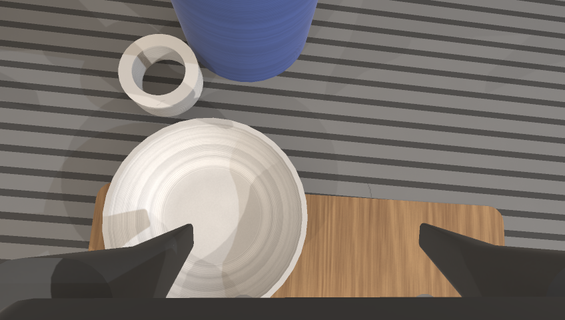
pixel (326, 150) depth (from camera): 222 millimeters
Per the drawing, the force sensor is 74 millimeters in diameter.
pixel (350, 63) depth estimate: 233 millimeters
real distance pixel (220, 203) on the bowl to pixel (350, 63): 131 millimeters
